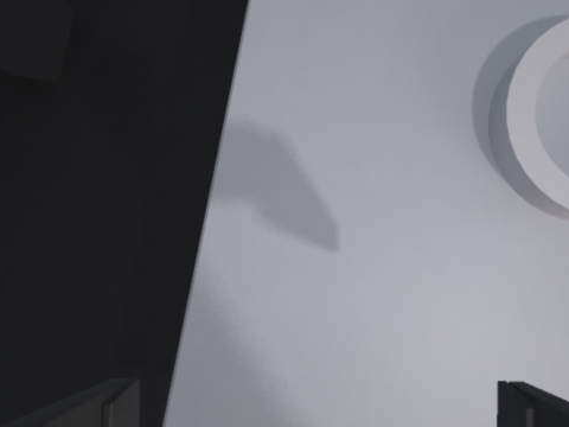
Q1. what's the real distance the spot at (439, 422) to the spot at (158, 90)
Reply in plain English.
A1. Straight-line distance, the spot at (439, 422) to the spot at (158, 90): 115.8 cm.

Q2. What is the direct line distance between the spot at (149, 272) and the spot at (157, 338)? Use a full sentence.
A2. From the spot at (149, 272) to the spot at (157, 338) it is 17.8 cm.

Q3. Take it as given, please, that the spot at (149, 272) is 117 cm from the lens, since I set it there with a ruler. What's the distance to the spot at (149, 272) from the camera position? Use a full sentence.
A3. The range from the camera to the spot at (149, 272) is 117 cm.

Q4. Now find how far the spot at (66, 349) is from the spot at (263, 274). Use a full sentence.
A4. Taking depth into account, the spot at (263, 274) and the spot at (66, 349) are 116.2 cm apart.

